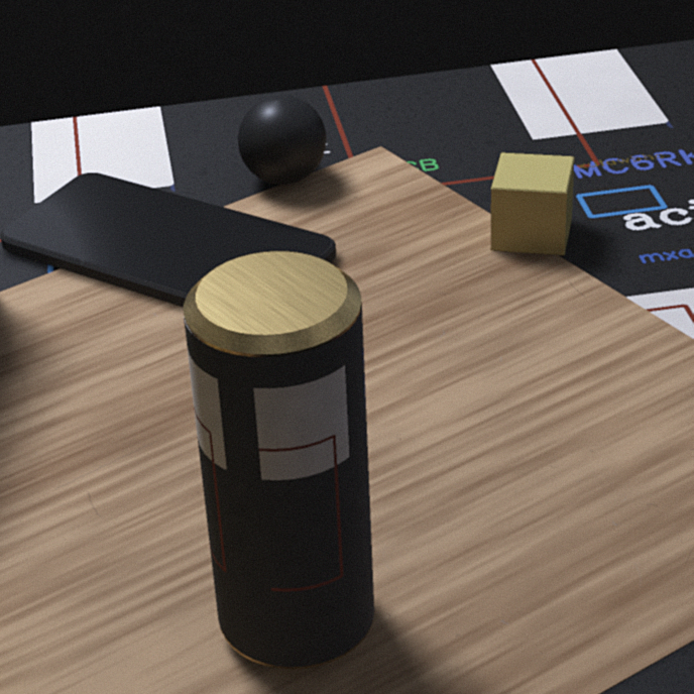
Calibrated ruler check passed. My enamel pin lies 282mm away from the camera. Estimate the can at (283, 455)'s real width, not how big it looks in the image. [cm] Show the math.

Distance ≈ 52.1 cm
Opposite edges: (201, 465), (367, 455)
Size in the image = √((367 - 201)² + (465 - 455)²) = 166 px
Focal length ≈ 1690 px
Physical size = distance × size in the image / focal length = 52.1 × 166 / 1690 = 5.1 cm
